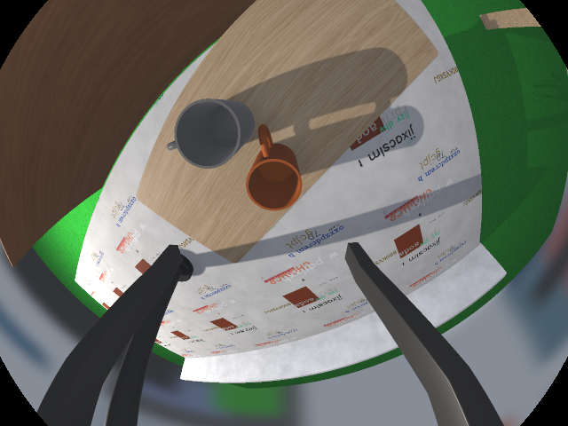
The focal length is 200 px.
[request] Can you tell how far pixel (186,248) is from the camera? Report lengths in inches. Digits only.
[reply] 16
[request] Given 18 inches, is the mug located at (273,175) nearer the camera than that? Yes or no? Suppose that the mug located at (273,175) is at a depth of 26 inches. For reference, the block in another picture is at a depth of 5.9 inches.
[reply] No
